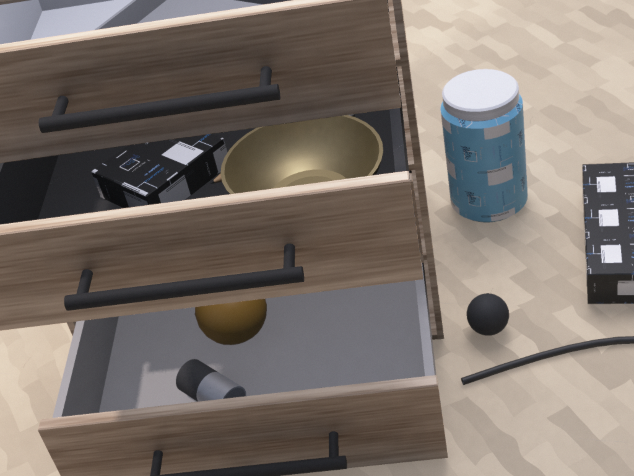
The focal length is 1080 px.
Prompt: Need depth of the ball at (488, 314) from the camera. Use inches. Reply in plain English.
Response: Approximately 39.3 in.

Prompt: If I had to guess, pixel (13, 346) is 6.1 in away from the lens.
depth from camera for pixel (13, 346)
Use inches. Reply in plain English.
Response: About 44.3 in.

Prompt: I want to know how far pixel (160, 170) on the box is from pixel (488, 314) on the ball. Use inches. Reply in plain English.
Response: approx 13 in

